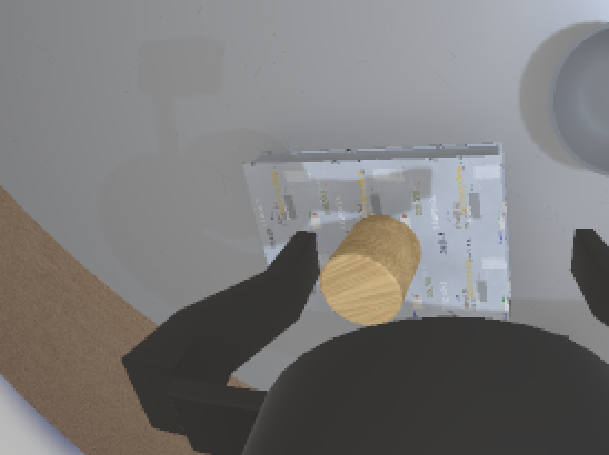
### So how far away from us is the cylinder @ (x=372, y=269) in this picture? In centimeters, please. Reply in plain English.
Somewhere near 26 centimeters.

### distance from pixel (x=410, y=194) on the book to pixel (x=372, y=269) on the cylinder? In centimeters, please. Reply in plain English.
Somewhere around 6 centimeters.

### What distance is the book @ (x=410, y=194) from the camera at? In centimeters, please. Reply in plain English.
Around 29 centimeters.

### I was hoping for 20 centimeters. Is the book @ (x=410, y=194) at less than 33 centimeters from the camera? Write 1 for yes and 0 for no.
1

